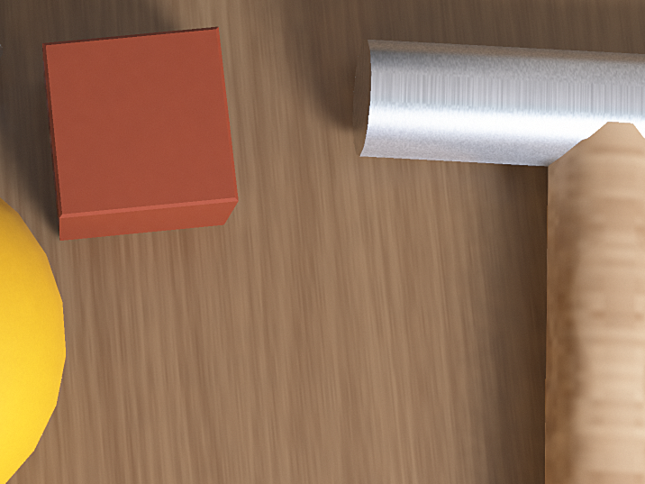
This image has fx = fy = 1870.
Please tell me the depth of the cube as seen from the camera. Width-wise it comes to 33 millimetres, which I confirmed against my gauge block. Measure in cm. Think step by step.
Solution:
Real span = 3.3 cm, as given
Edges: (50, 142), (229, 124)
Span in the image = sqrt((229 - 50)^2 + (142 - 124)^2) = 180 px
Depth = focal length * real span / span in the image = 1870 * 3.3 / 180 = 34.3 cm
